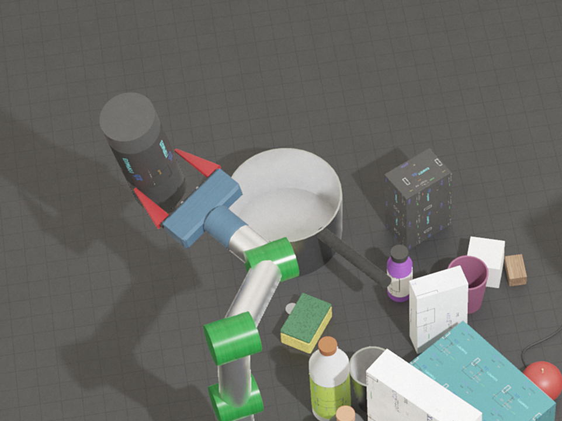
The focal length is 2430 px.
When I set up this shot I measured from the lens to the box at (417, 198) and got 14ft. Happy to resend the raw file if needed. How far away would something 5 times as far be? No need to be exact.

70ft.

